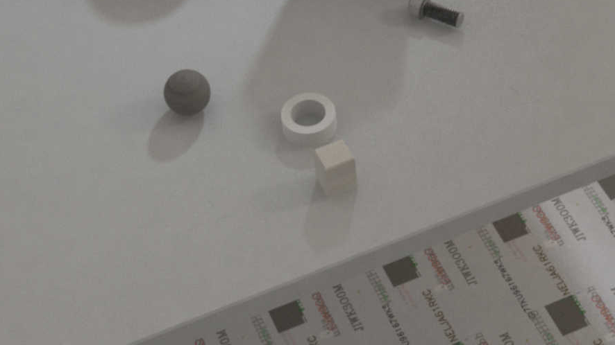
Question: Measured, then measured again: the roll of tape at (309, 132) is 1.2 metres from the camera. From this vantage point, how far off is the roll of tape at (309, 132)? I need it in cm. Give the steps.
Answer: Distance ≈ 120.0 cm (your figure)
Answer: 120.0 cm
